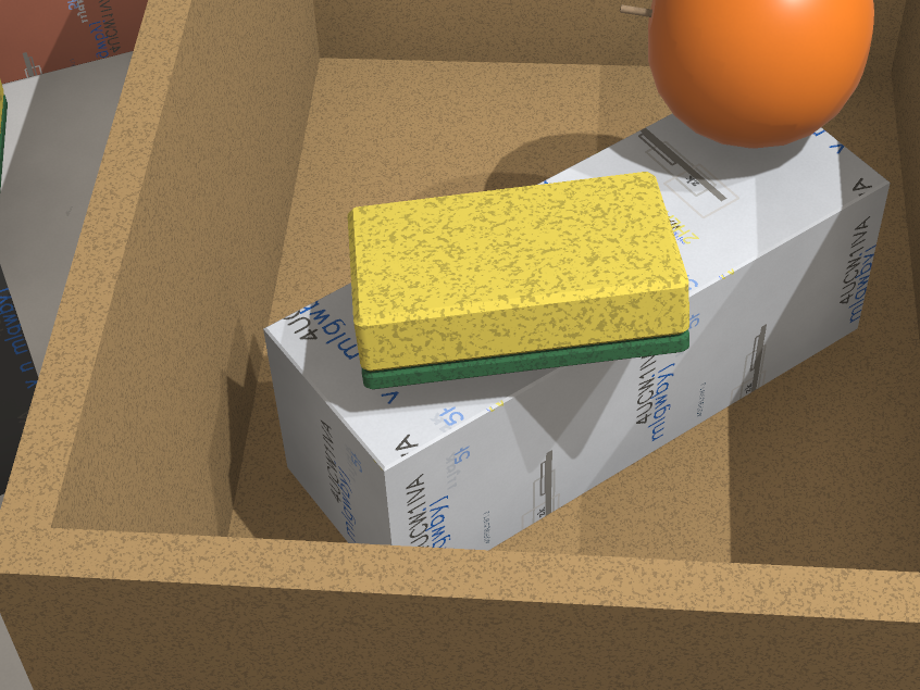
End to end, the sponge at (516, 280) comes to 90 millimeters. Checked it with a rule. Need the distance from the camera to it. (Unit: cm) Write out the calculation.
True size ≈ 9.0 cm (as stated)
Endpoints: (353, 299), (681, 259)
Size in pixels = √((681 - 353)² + (299 - 259)²) = 330 px
Focal length ≈ 1780 px
Depth = focal length · true size / size in pixels = 1780 · 9.0 / 330 = 48.5 cm
